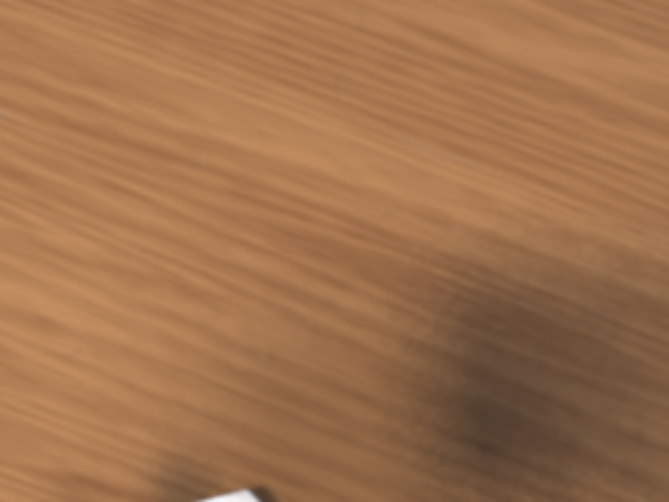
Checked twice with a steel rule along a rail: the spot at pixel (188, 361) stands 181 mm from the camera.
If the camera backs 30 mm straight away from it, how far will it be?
211 mm
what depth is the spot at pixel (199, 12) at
around 198 mm
